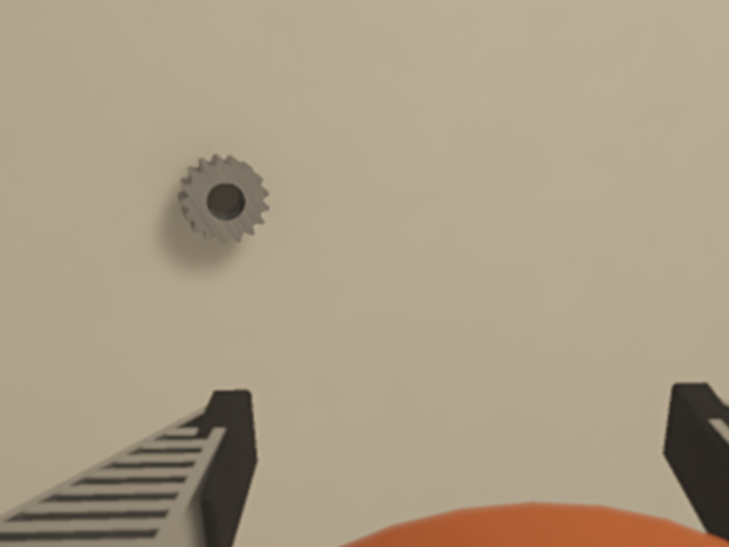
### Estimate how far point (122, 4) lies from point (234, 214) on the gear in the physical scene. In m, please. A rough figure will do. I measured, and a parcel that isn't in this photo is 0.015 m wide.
roughly 0.08 m

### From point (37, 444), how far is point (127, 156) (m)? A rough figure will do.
roughly 0.12 m

